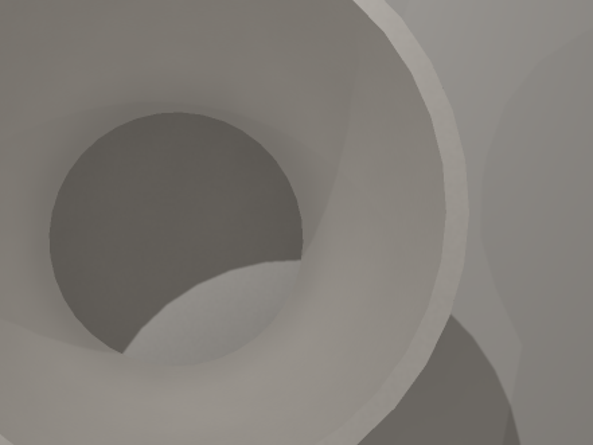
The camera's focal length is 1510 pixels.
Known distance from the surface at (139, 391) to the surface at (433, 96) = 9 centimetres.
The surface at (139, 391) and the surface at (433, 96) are 9 centimetres apart.
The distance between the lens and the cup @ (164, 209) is 30 centimetres.
